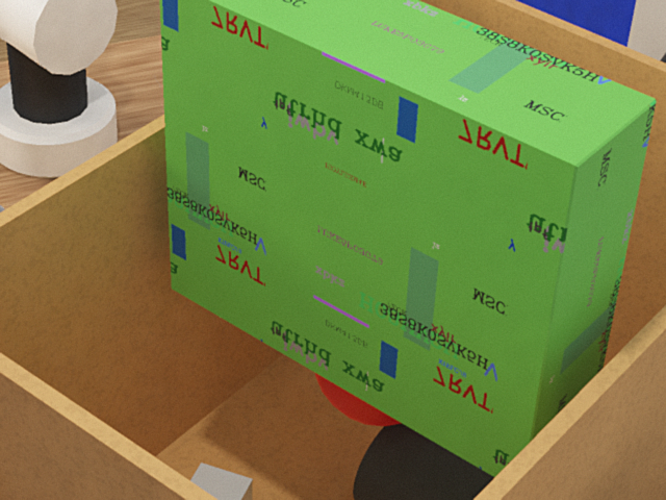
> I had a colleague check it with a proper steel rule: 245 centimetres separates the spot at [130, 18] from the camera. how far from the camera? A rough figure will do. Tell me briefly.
You said it's 245 centimetres.
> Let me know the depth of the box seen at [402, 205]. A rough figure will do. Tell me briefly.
Depth: 55 centimetres.
